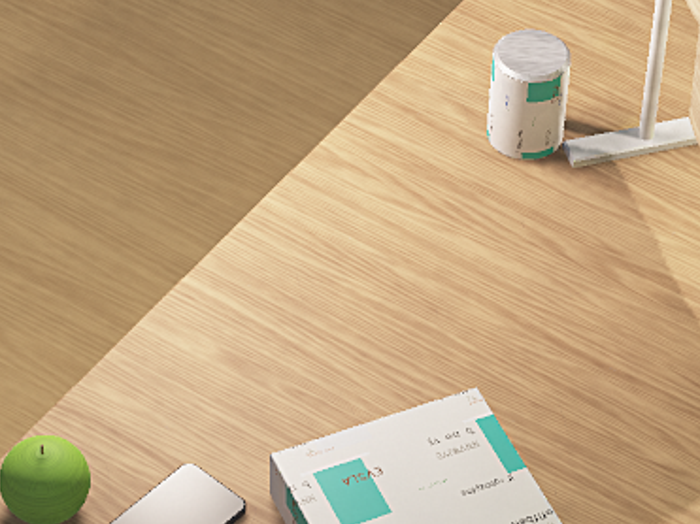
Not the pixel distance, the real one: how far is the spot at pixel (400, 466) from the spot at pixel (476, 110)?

0.51 m

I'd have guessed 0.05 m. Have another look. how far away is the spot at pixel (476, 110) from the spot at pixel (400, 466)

0.51 m

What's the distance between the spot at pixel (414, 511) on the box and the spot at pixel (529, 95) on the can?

0.49 m

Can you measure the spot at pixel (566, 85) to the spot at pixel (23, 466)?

0.67 m

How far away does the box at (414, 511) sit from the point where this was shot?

2.35 m

